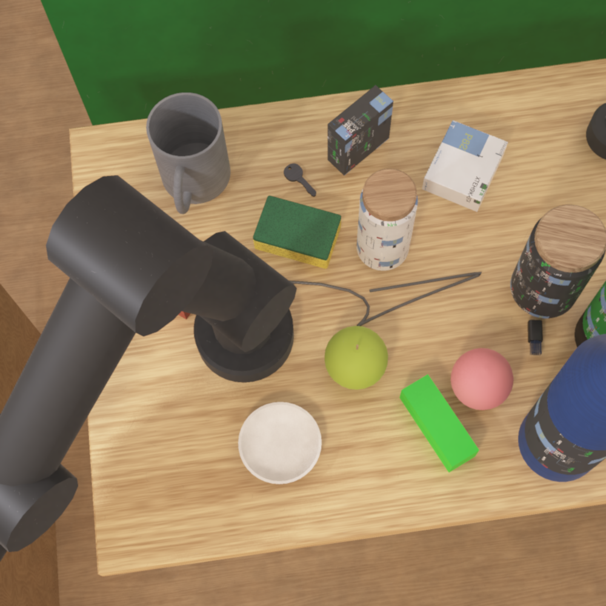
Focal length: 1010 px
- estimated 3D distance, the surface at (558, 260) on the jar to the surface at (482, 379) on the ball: 14.6 centimeters.
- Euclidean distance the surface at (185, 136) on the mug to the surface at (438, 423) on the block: 45.7 centimeters.
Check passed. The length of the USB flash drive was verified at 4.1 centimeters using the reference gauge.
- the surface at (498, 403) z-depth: 107.1 centimeters.
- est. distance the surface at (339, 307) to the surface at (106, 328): 43.8 centimeters.
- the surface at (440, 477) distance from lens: 108.5 centimeters.
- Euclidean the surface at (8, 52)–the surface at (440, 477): 153.8 centimeters.
